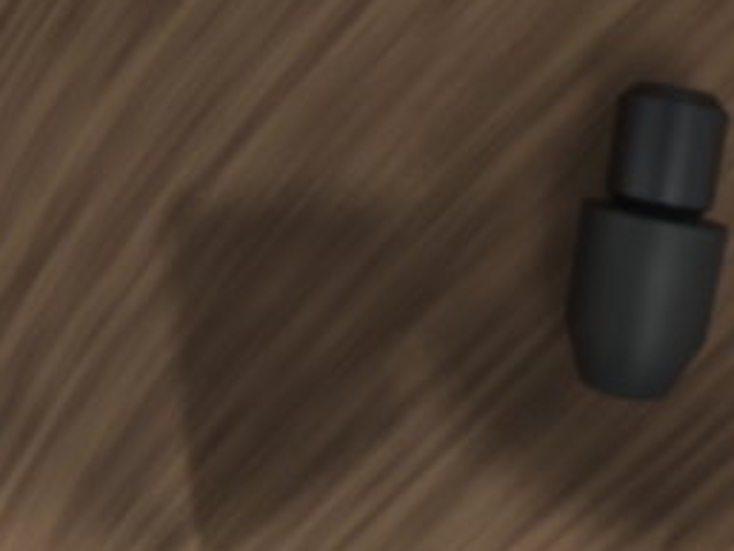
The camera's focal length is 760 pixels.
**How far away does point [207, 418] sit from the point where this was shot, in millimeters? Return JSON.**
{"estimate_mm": 100}

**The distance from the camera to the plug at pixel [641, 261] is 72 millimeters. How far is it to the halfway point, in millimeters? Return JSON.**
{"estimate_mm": 36}

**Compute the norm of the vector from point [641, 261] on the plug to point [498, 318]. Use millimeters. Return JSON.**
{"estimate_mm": 24}

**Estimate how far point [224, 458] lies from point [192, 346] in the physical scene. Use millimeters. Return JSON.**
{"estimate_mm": 16}

